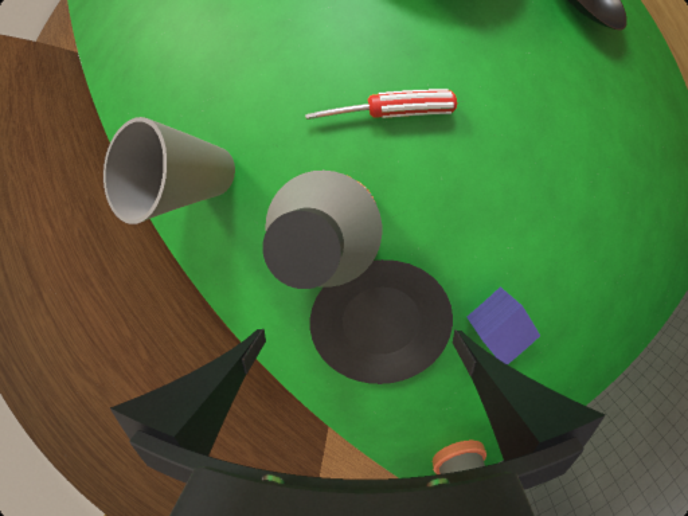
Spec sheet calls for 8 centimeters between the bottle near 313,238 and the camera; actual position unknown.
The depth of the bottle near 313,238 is 9 centimeters.
